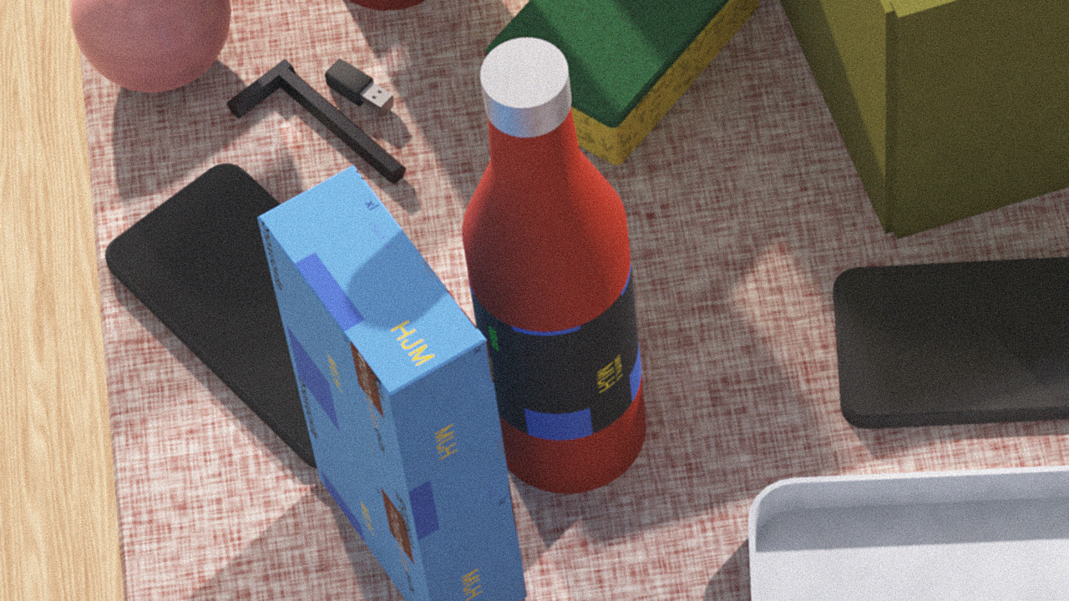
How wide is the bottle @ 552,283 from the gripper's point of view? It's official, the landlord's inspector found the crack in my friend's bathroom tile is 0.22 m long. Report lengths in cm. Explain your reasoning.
Depth ~ 135.4 cm
Endpoints: (469, 278), (629, 253)
Size in the image = sqrt((629 - 469)**2 + (278 - 253)**2) = 162 px
Focal length ~ 3750 px
Real size = depth * size in the image / focal length = 135.4 * 162 / 3750 = 5.8 cm
